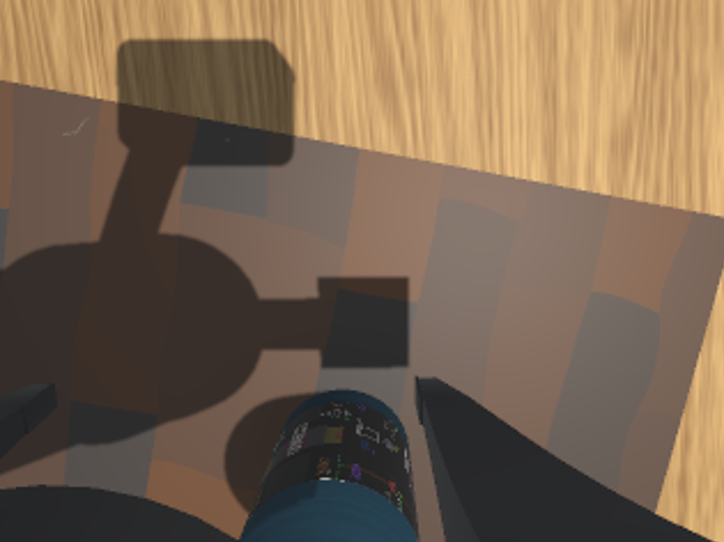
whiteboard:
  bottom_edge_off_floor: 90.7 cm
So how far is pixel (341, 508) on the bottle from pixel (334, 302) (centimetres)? Approx. 10.1 cm.
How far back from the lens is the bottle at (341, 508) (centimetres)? Approx. 16.9 cm.
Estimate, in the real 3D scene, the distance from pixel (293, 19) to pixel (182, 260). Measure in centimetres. Approx. 10 cm.
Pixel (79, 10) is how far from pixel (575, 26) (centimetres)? Approx. 18.3 cm.
